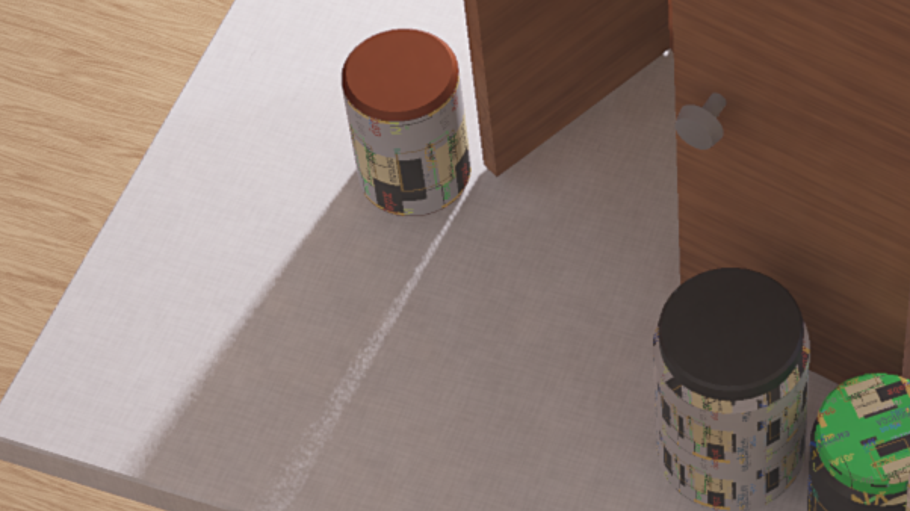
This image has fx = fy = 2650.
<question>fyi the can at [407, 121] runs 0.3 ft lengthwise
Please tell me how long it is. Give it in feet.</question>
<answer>It's 0.3 ft long.</answer>
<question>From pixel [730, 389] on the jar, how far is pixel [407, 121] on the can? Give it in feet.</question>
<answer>Straight line: 0.7 ft.</answer>
